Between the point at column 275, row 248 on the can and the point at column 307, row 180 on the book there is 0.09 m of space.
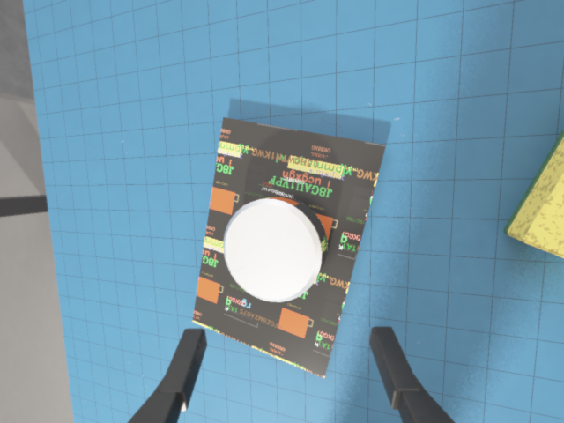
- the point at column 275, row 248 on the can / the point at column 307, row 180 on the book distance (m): 0.09
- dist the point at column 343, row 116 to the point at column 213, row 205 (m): 0.2
